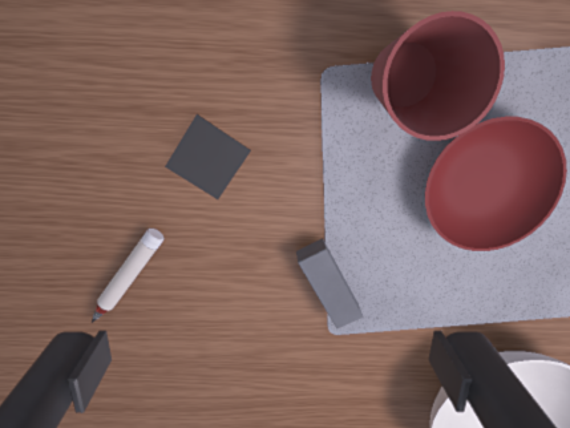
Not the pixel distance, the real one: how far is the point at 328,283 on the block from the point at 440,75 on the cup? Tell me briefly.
Around 21.1 centimetres, point to point.
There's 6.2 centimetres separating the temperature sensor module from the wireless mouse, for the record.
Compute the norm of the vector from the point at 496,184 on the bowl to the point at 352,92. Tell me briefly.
Looks like 16.6 centimetres.
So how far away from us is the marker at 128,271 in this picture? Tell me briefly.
Around 38.8 centimetres.
